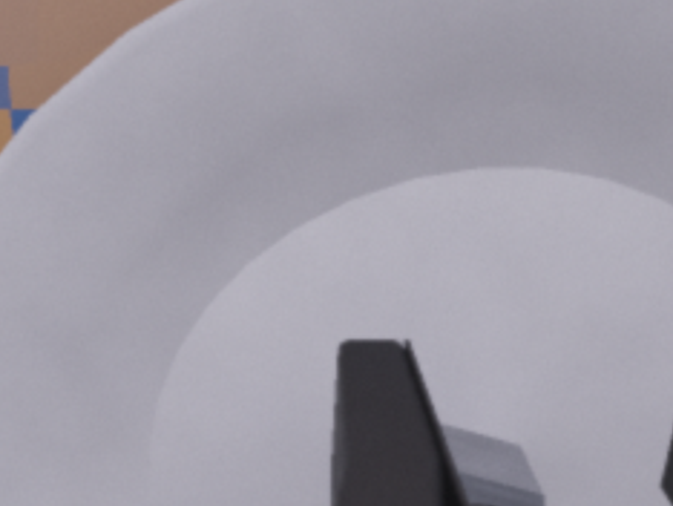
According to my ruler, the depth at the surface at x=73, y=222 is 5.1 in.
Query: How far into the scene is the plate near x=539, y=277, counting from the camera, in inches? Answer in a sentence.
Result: The distance from the camera to the plate near x=539, y=277 is 6.1 in.
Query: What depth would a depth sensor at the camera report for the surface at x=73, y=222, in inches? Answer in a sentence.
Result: The distance between the lens and the surface at x=73, y=222 is 5.1 in.
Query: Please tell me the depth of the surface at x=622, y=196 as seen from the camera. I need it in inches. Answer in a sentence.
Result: The distance between the lens and the surface at x=622, y=196 is 5.9 in.
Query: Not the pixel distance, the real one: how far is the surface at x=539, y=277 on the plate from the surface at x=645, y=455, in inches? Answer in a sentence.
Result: A string stretched from the surface at x=539, y=277 on the plate to the surface at x=645, y=455 would measure 1.6 in.
